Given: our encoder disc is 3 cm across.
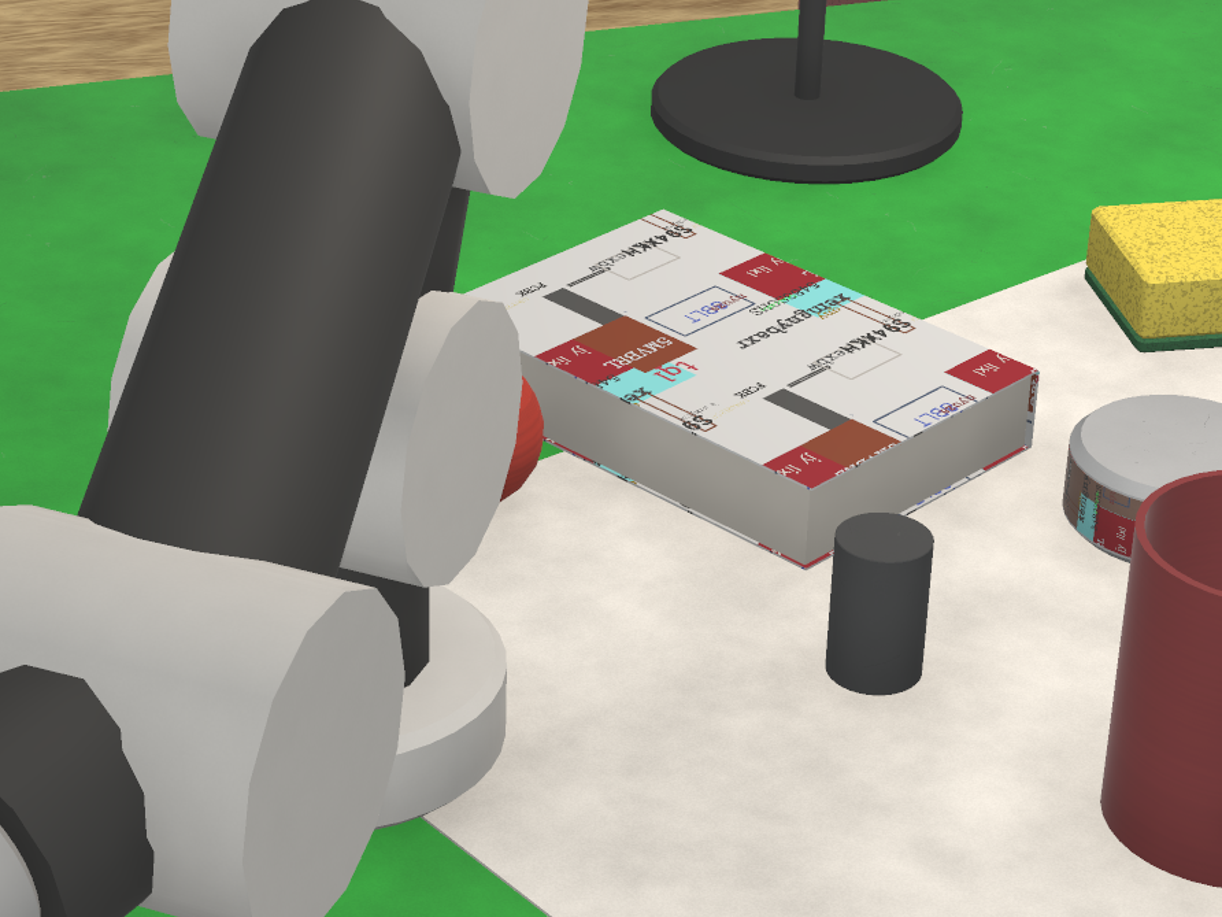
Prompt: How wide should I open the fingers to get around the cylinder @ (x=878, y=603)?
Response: 3.3 cm

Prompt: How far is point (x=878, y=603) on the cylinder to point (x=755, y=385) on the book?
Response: 16.8 cm

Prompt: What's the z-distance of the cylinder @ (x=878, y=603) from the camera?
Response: 118.2 cm

